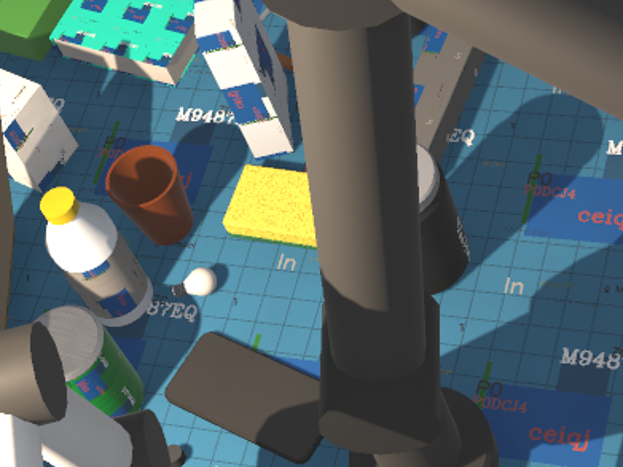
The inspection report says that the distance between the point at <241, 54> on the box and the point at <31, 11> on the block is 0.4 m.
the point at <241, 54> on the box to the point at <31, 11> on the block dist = 0.4 m
